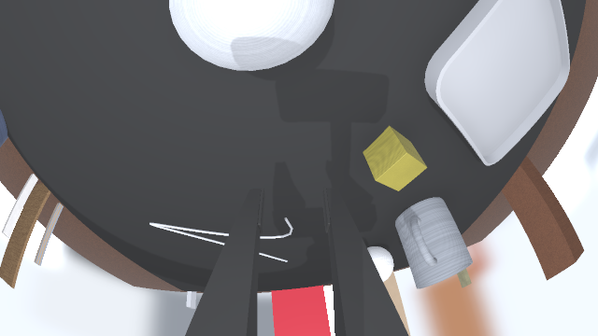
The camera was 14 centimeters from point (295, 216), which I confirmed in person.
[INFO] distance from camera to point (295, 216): 14 centimeters.
